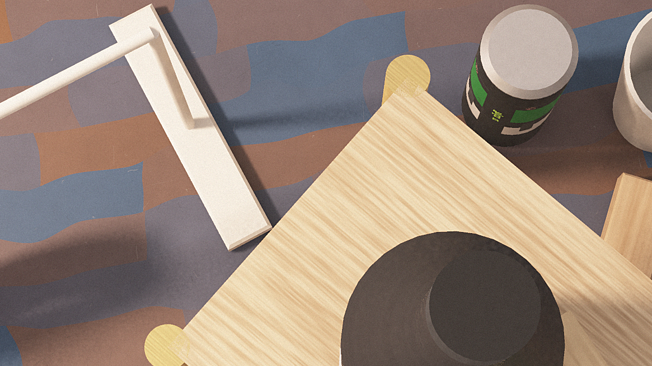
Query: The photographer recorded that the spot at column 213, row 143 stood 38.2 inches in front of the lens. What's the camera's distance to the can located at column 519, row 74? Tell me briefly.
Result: That's 33.5 inches.
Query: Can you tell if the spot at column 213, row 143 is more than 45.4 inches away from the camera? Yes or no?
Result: No
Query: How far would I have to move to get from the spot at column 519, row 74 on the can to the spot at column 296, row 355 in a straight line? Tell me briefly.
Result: 8.7 inches
